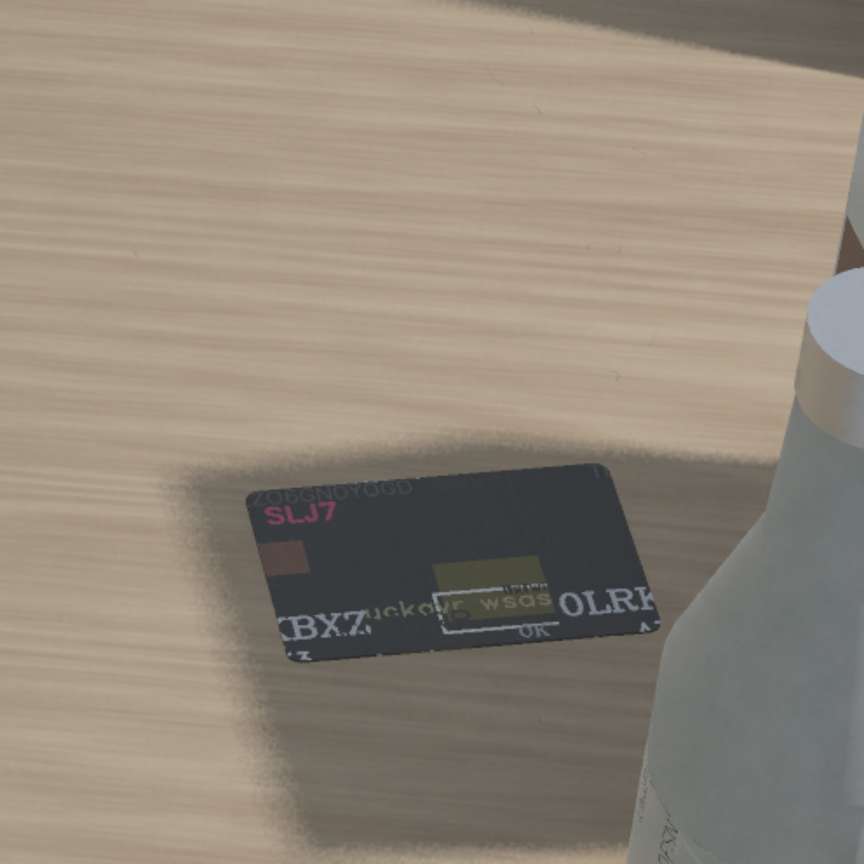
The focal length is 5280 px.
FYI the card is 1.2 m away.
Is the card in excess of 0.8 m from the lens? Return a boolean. True
